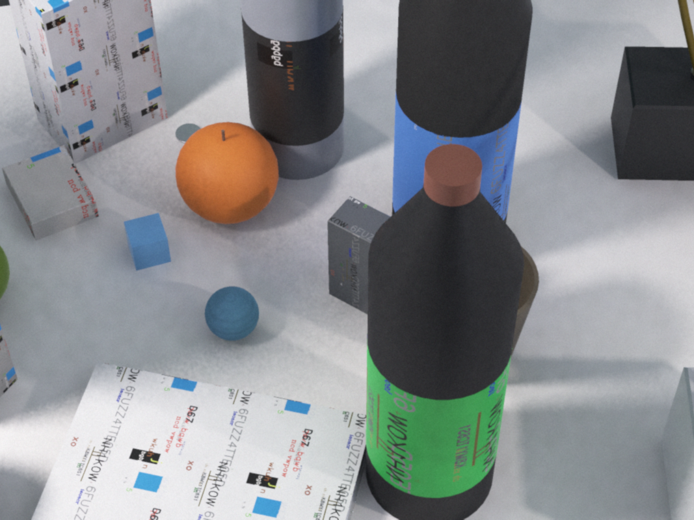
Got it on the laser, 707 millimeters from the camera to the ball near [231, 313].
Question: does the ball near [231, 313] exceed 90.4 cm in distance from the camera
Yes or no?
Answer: No

